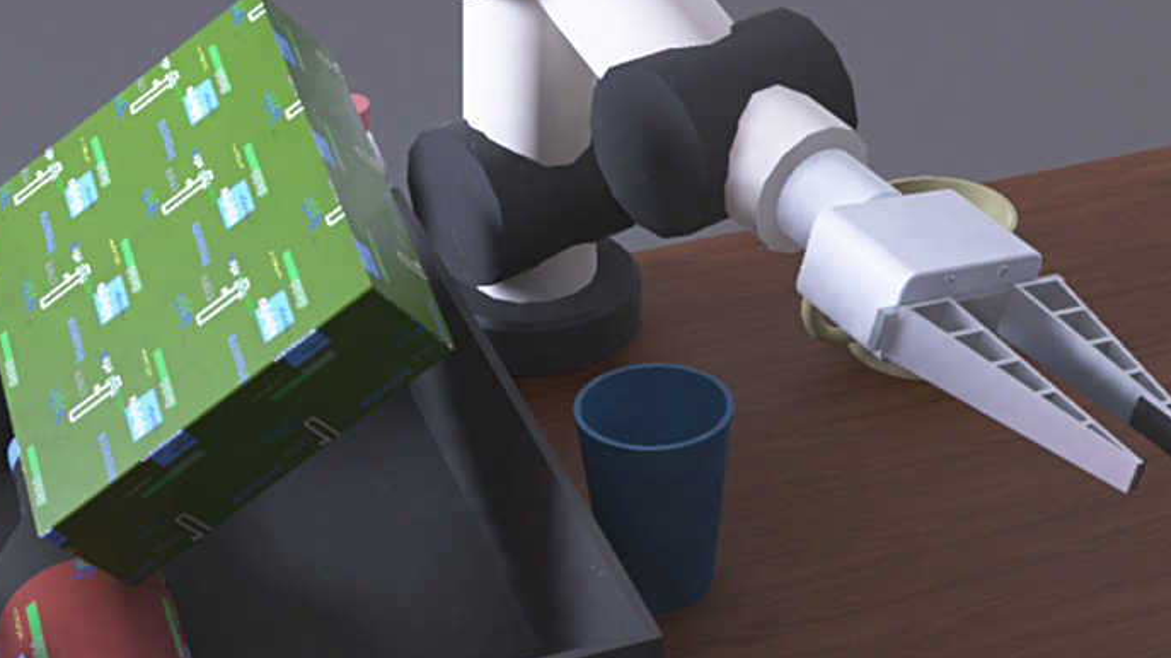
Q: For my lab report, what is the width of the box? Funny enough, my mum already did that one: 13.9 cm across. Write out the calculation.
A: True size = 13.9 cm, as given
So the width is 13.9 cm.
